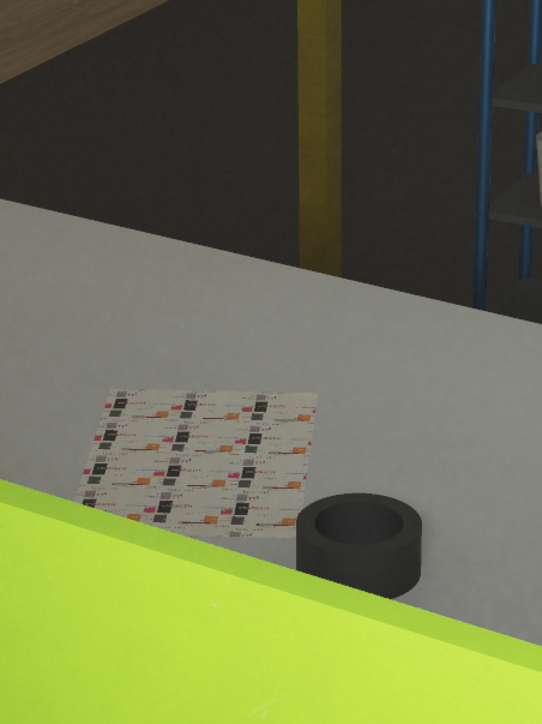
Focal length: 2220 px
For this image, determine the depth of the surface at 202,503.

2026 millimetres

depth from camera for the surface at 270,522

1991 millimetres

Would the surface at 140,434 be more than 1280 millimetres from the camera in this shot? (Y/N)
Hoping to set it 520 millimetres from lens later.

Y

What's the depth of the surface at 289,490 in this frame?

2046 millimetres

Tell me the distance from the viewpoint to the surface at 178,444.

2134 millimetres

